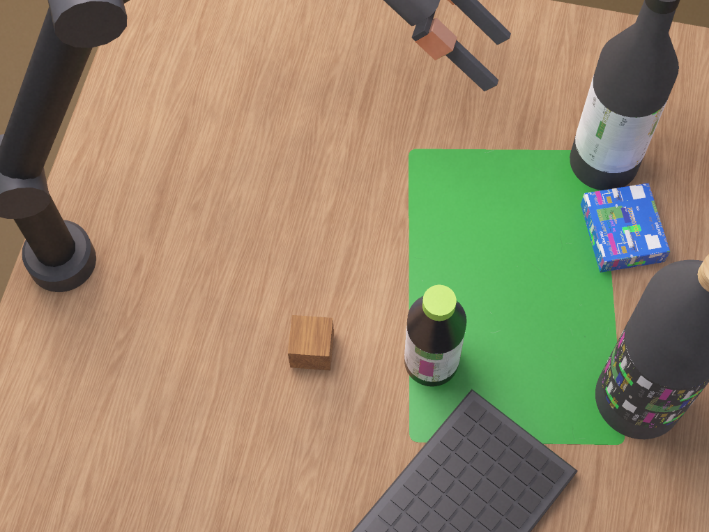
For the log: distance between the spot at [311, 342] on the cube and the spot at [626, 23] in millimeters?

Straight line: 549 mm.

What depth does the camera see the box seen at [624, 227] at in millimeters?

1238 mm.

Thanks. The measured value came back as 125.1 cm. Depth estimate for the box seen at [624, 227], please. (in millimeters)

Depth: 1251 mm.

